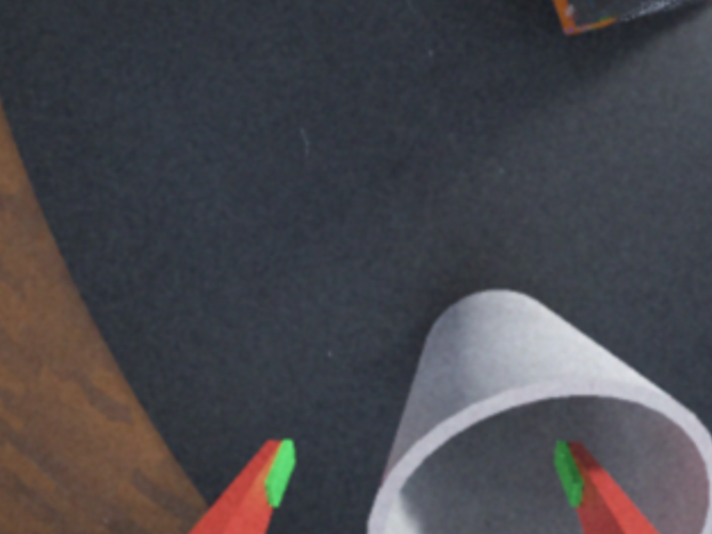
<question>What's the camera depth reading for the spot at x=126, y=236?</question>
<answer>18.9 centimetres.</answer>
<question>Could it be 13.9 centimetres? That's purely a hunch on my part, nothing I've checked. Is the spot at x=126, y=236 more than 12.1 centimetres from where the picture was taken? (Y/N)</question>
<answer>Y.</answer>
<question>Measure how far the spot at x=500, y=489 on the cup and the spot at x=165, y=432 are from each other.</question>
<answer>12.9 centimetres.</answer>
